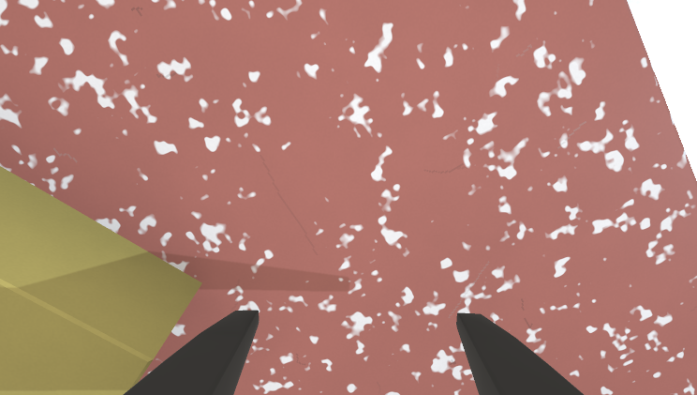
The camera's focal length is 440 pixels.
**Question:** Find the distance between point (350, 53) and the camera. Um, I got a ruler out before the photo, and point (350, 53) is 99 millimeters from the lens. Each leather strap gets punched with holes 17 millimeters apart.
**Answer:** 99 millimeters.

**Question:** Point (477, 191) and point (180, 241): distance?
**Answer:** Approximately 75 millimeters.

